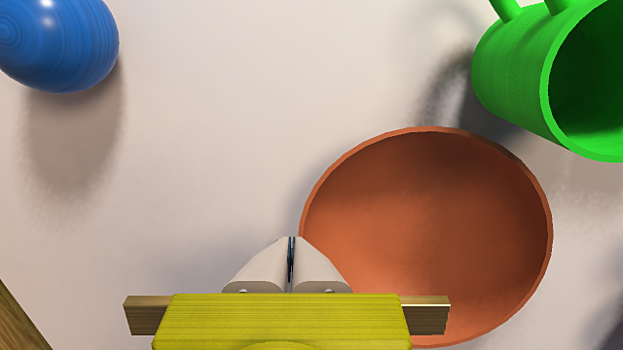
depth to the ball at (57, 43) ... 19 cm
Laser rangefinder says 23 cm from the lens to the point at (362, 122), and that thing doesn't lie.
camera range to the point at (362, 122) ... 23 cm
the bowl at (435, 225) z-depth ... 24 cm
